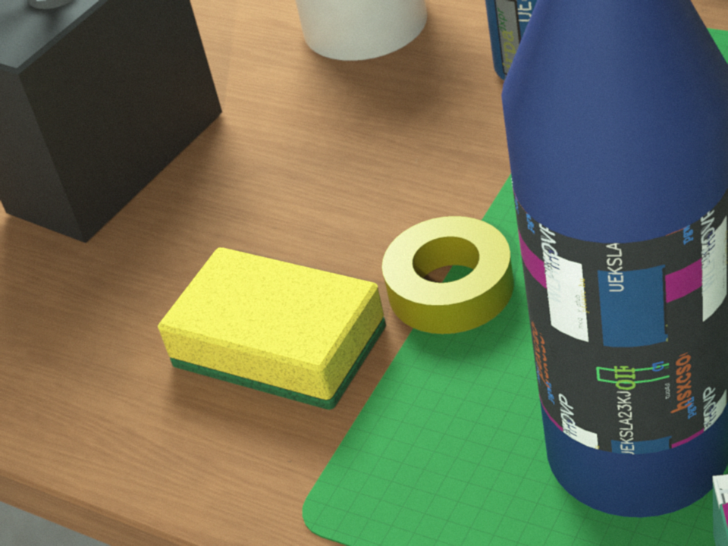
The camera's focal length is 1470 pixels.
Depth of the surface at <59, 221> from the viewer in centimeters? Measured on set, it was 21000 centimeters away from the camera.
21000 centimeters can't be right. It looks like about 77.2 centimeters.

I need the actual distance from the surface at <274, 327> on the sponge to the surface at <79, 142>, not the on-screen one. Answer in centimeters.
They're about 16 centimeters apart.

